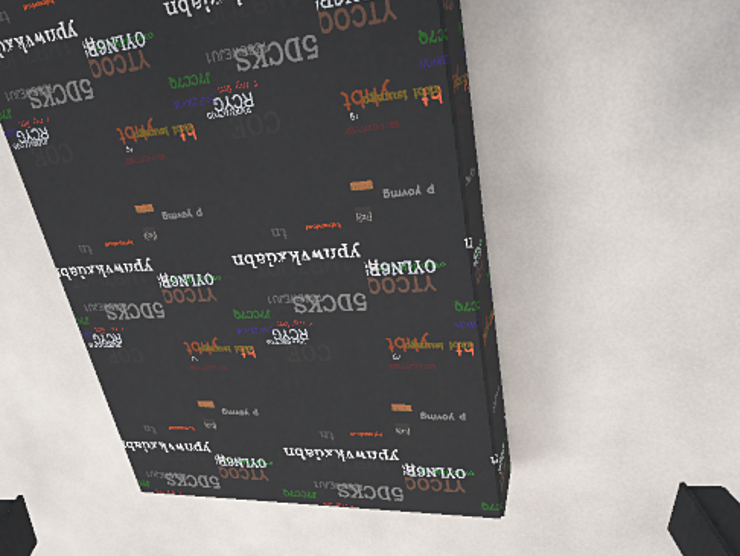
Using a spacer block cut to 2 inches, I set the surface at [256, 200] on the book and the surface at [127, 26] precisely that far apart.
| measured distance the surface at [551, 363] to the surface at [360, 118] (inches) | 3 |
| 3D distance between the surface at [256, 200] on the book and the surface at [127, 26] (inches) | 2 |
